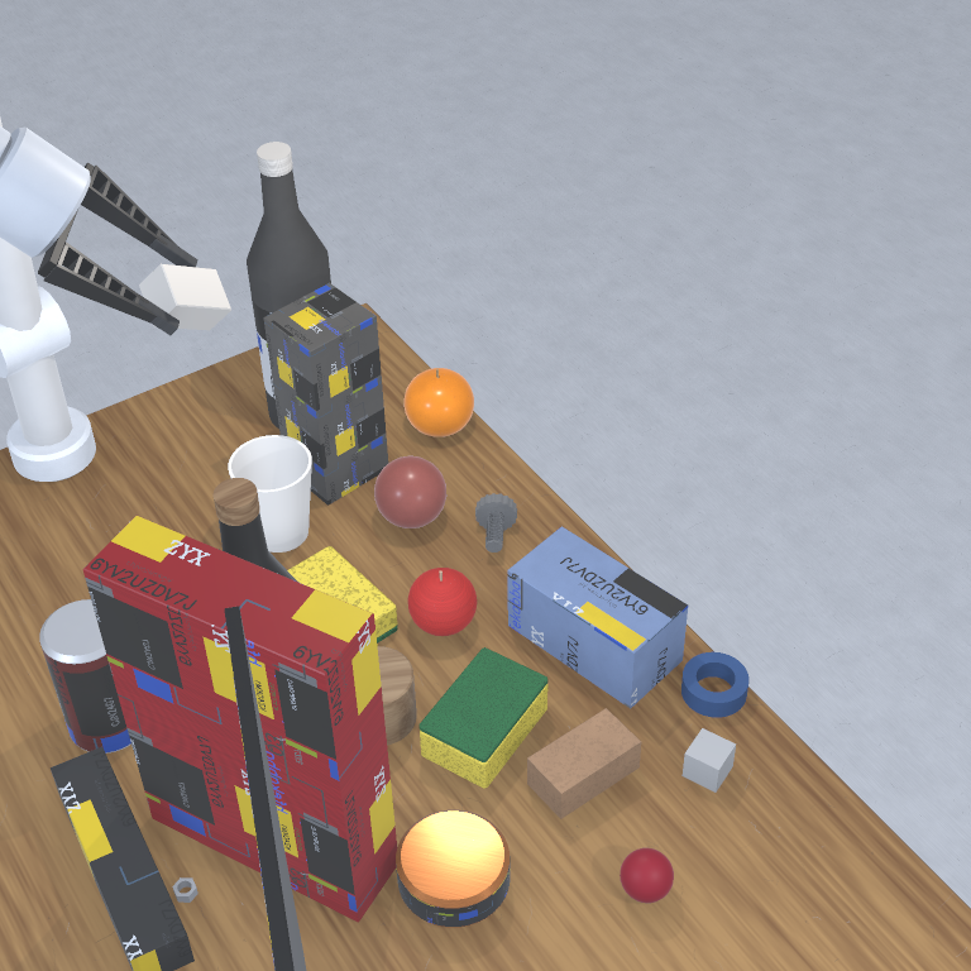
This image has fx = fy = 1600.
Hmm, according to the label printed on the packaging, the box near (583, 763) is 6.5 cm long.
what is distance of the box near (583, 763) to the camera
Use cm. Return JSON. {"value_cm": 91.3}
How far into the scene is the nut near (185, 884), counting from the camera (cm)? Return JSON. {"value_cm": 89.2}
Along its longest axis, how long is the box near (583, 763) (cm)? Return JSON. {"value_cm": 6.5}
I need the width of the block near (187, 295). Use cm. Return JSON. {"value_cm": 4.3}
